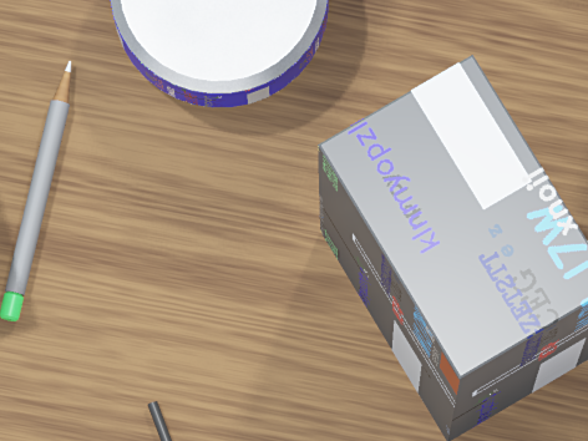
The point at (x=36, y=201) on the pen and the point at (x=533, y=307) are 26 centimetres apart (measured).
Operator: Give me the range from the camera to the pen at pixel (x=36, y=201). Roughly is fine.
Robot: 167 centimetres
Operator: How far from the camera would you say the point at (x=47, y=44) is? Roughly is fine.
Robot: 169 centimetres
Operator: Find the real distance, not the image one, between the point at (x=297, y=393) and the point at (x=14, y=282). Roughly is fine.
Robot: 12 centimetres
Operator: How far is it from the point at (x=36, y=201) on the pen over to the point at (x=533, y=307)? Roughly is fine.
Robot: 26 centimetres
